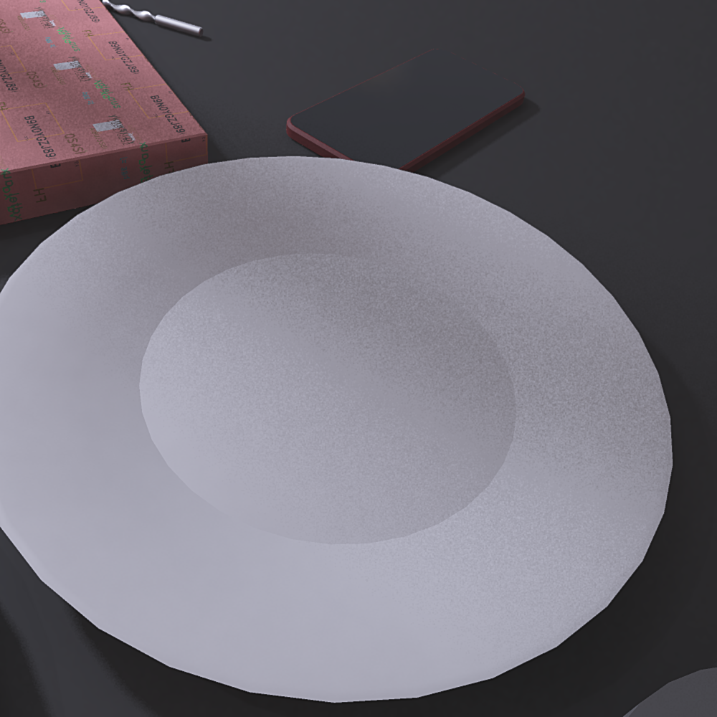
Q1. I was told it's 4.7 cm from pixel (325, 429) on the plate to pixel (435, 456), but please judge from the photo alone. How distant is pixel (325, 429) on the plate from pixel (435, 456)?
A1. Estimated: 4.1 cm.

